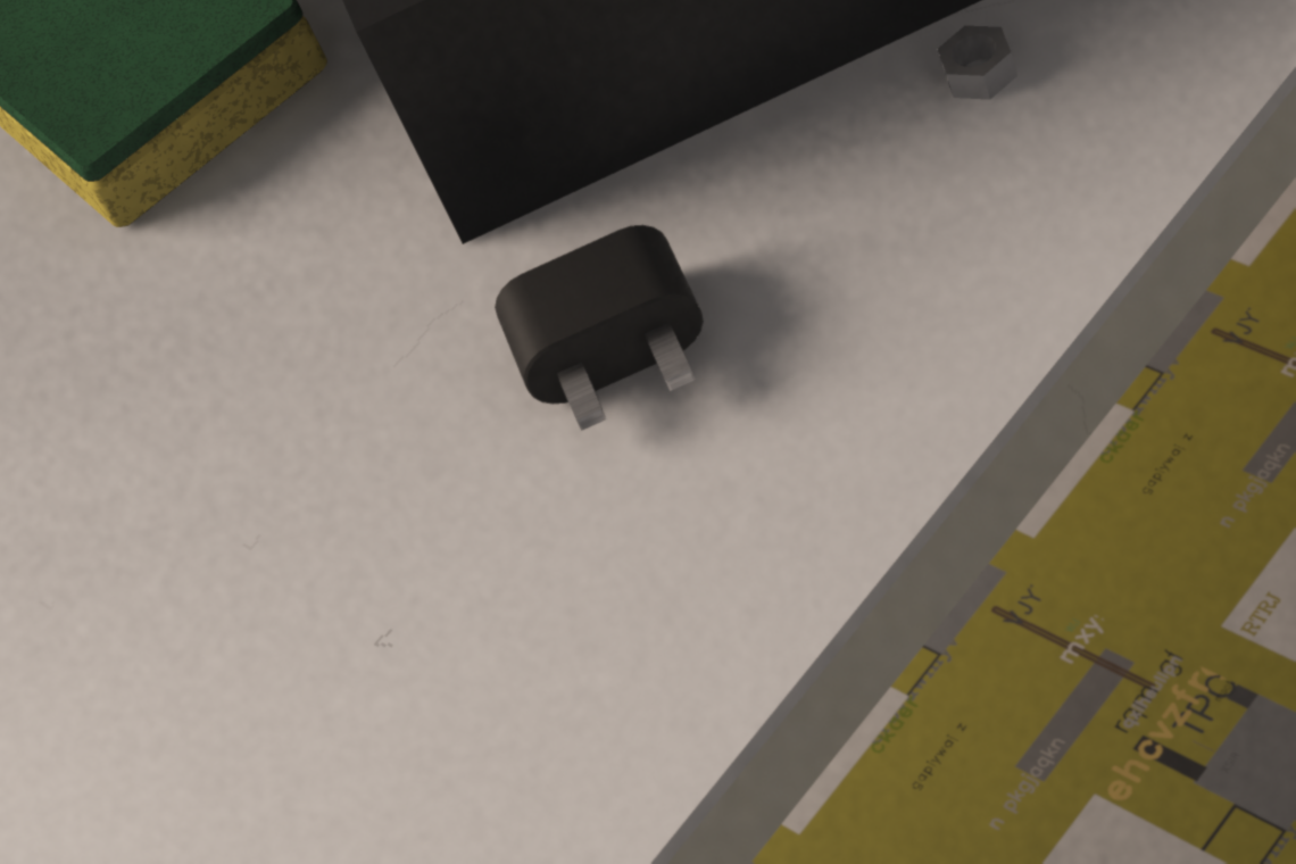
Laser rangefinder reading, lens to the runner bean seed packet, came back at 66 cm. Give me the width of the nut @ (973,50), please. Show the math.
Depth ≈ 72.2 cm
Edge pixels: (944, 73), (1009, 51)
Apparent span = sqrt((1009 - 944)^2 + (73 - 51)^2) = 69 px
Focal length ≈ 3040 px
Actual span = depth * apparent span / focal length = 72.2 * 69 / 3040 = 1.6 cm
